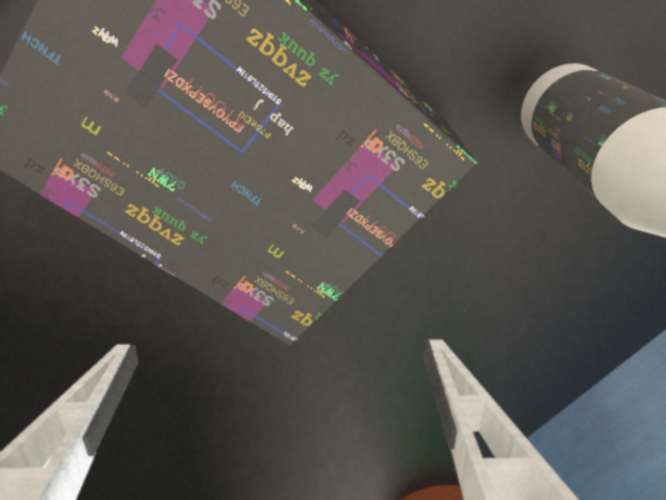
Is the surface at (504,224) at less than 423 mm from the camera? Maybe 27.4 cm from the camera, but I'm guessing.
yes
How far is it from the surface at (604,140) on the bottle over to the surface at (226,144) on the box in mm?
146
